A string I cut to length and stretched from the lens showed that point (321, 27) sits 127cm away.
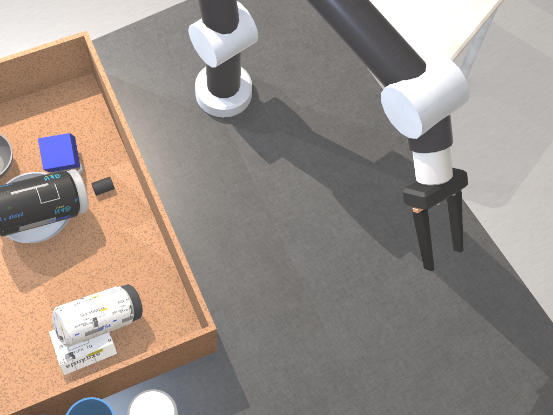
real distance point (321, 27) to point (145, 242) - 41cm
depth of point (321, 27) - 127cm
